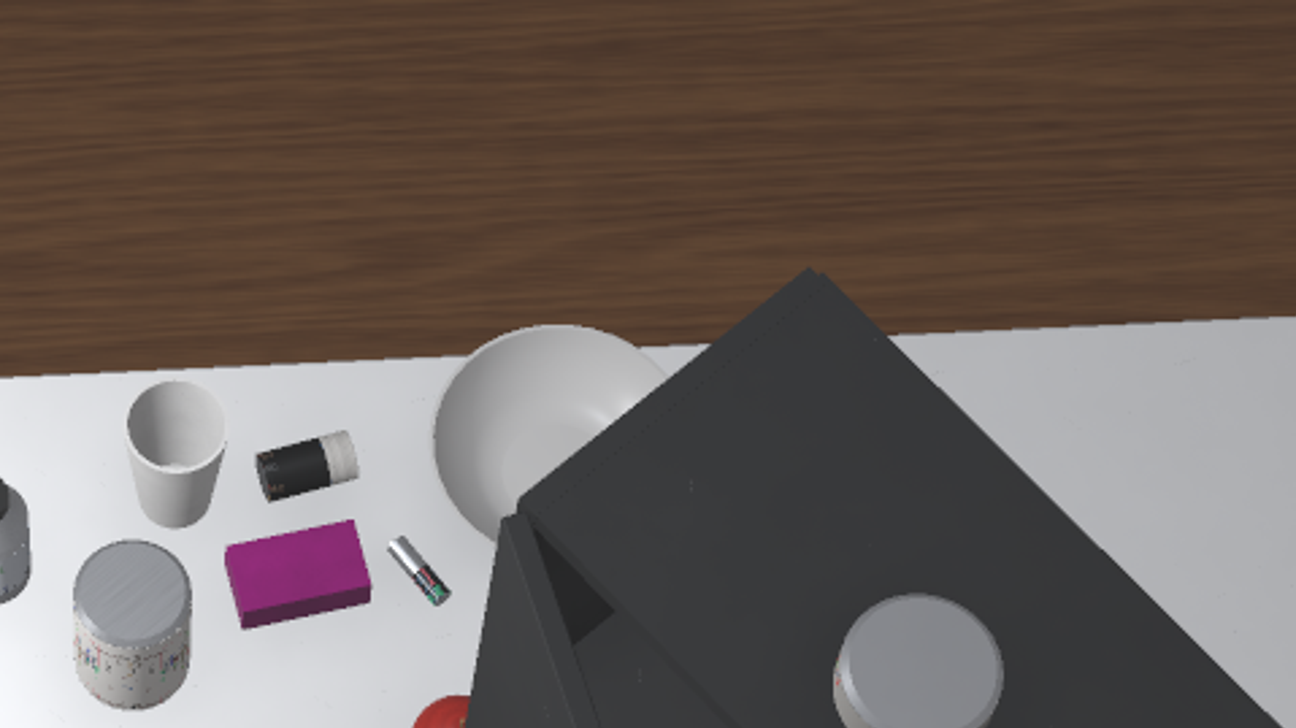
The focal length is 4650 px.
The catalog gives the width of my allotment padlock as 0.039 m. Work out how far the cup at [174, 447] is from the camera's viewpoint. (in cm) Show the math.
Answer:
Real span ≈ 6.1 cm
Edge pixels: (128, 451), (223, 451)
Span in pixels = 223 - 128 = 95 px
Depth = focal length · real span / span in pixels = 4650 · 6.1 / 95 = 298.6 cm
